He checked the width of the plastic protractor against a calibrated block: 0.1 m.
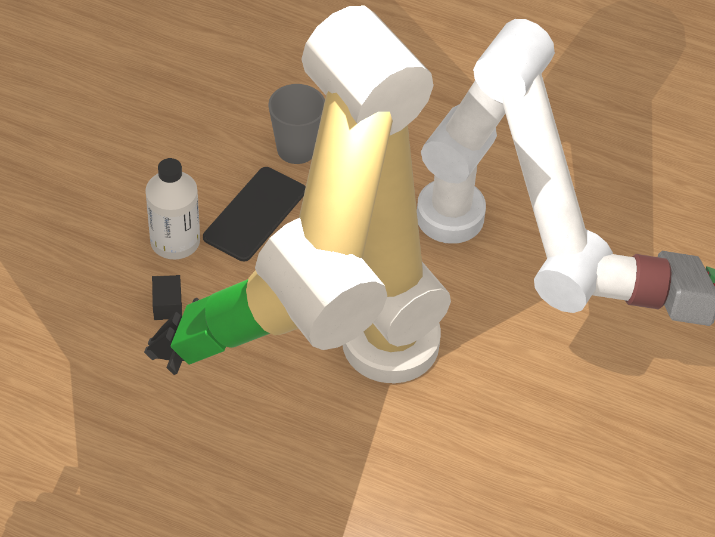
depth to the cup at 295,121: 2.4 m
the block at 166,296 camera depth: 2.2 m
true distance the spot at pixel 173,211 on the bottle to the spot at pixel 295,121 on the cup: 0.3 m
